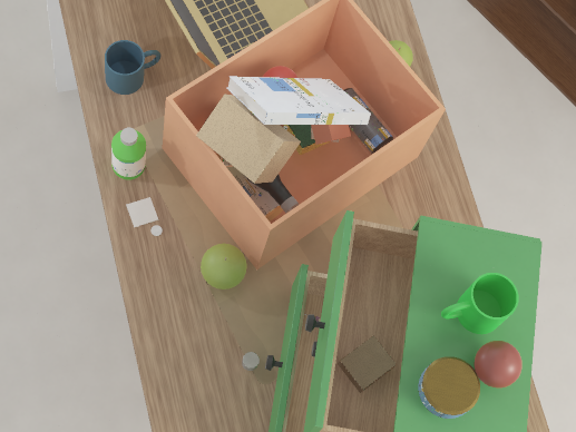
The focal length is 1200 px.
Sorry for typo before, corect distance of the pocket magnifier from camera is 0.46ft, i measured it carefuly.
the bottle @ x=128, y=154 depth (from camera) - 7ft
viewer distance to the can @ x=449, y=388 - 6ft
